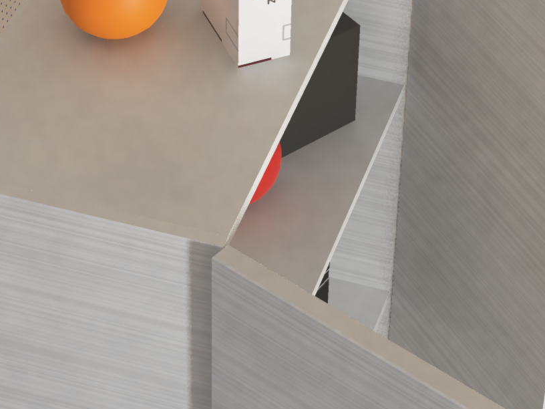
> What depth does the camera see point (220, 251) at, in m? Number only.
1.31
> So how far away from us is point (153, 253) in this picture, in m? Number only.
1.33
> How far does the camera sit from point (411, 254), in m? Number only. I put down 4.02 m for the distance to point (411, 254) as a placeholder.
1.85
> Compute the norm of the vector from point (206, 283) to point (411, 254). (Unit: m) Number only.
0.53
